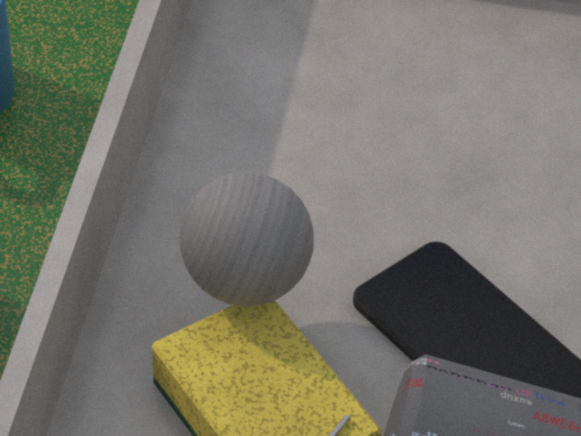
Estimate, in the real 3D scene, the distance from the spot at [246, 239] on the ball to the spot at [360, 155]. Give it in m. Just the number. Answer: 0.195
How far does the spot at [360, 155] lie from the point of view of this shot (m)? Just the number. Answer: 1.161
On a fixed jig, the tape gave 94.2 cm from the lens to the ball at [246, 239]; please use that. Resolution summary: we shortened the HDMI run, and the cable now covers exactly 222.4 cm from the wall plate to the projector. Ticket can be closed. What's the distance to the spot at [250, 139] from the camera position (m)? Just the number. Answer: 1.118
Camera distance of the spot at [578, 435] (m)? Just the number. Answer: 0.875
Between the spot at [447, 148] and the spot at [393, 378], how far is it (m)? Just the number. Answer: 0.176
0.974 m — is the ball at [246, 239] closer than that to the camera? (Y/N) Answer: Y.
